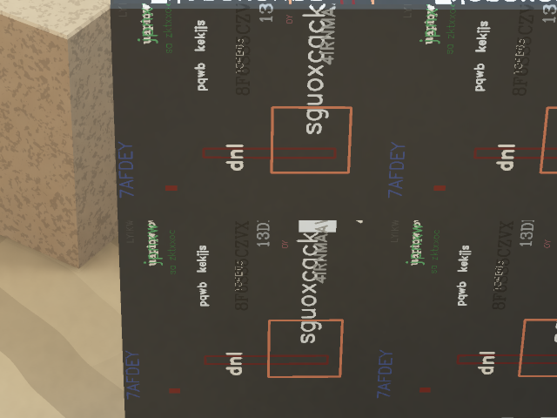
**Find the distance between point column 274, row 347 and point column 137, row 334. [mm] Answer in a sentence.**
That's roughly 34 millimetres.

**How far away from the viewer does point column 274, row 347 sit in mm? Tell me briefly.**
541 millimetres.

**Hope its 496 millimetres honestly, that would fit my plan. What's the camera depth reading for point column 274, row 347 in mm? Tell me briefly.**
Looks like 541 millimetres.

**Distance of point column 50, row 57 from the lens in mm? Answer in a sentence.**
The camera is 660 millimetres from point column 50, row 57.

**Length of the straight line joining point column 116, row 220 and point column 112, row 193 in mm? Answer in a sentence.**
The distance is about 12 millimetres.

